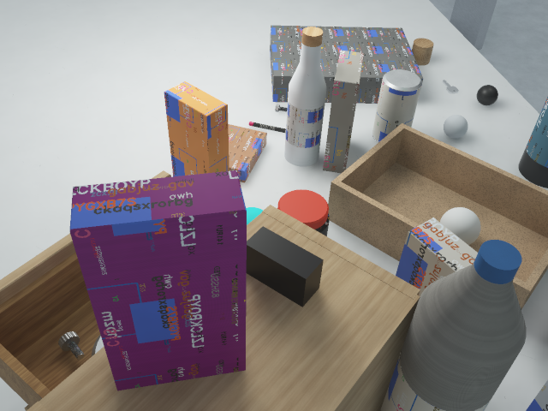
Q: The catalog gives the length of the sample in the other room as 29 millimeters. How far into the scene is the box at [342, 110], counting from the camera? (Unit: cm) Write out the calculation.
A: Physical span ≈ 19.6 cm
Edges: (333, 172), (351, 51)
Span in pixels = sqrt((351 - 333)^2 + (172 - 51)^2) = 122 px
Focal length ≈ 570 px
Depth = focal length * physical span / span in pixels = 570 * 19.6 / 122 = 91.6 cm
